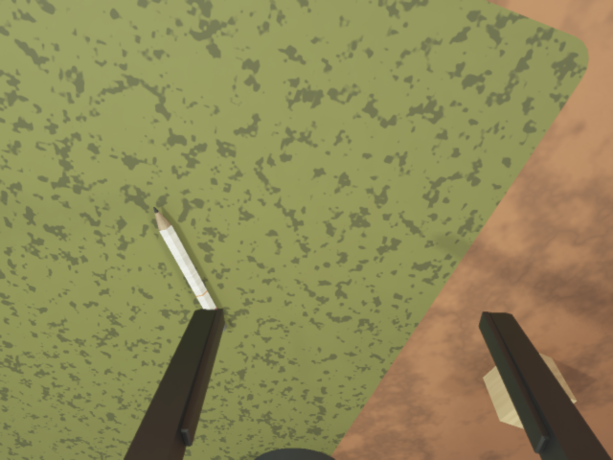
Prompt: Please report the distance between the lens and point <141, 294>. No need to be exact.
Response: Looks like 28 cm.

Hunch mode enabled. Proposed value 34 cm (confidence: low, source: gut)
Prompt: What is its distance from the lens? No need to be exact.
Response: 28 cm, roughly.

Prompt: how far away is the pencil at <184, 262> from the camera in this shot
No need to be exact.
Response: Roughly 25 cm from the viewpoint.

